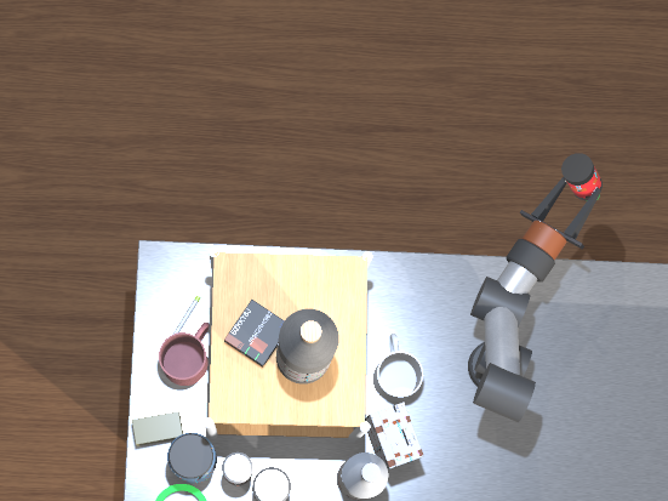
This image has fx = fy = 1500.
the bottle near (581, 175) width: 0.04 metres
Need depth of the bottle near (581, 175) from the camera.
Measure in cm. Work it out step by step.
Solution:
Real size = 4.0 cm, as given
Opposite edges: (568, 184), (594, 168)
Apparent size = √((594 − 568)² + (184 − 168)²) = 31 px
Distance = focal length × real size / apparent size = 1500 × 4.0 / 31 = 193.5 cm
